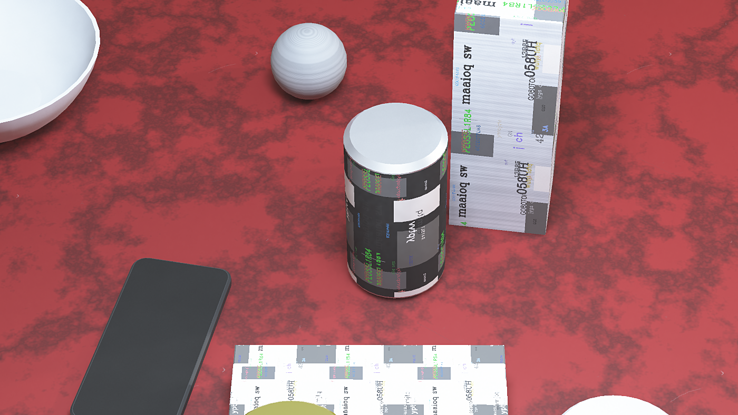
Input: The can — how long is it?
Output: The true length of the can, not its pixel size, is 132 millimetres.
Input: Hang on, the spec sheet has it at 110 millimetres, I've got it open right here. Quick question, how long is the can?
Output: The true length of the can, not its pixel size, is 110 millimetres.
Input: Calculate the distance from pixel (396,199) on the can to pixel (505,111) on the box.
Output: The Euclidean distance from pixel (396,199) on the can to pixel (505,111) on the box measures 82 millimetres.
